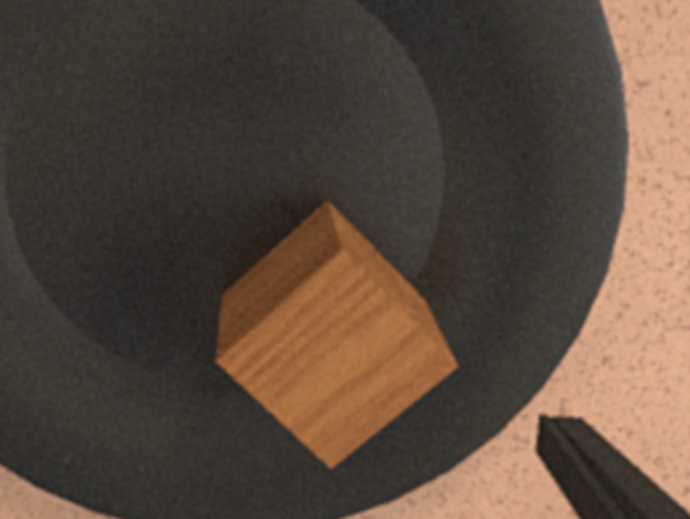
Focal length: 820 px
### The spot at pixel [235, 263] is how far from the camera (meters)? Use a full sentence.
The range from the camera to the spot at pixel [235, 263] is 0.249 metres.

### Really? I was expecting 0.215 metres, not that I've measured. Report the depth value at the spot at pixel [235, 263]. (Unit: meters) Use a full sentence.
In camera coordinates, the spot at pixel [235, 263] has a depth of 0.249 metres.

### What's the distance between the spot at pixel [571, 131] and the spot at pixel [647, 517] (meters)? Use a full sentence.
Measured in 3D, the distance from the spot at pixel [571, 131] to the spot at pixel [647, 517] is 0.151 metres.

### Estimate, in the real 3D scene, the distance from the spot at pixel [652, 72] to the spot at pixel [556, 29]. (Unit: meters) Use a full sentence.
The distance from the spot at pixel [652, 72] to the spot at pixel [556, 29] is 0.038 metres.

